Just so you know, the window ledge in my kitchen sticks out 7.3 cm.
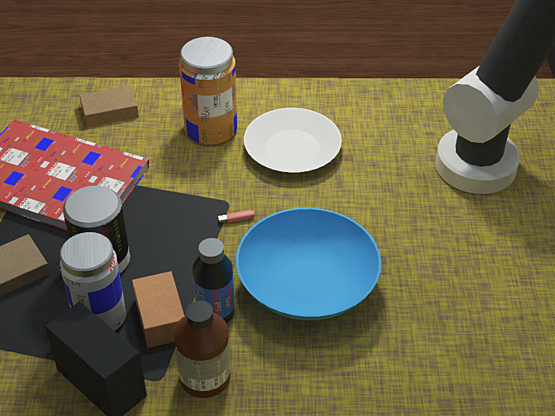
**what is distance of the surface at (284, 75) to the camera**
276.4 cm

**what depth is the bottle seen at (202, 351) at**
103.9 cm

